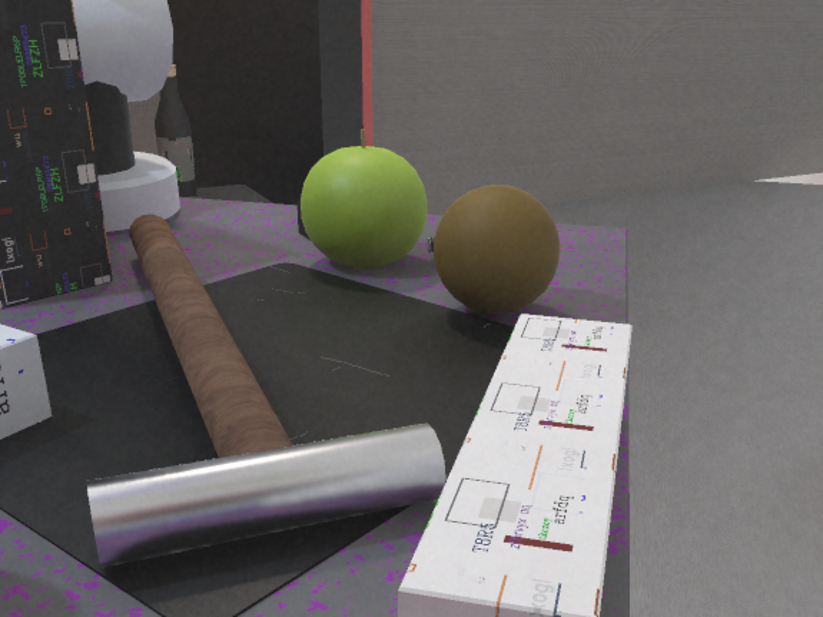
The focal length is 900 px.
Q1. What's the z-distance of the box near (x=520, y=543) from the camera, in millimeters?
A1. 225 mm

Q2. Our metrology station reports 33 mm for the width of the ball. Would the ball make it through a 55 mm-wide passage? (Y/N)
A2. Y

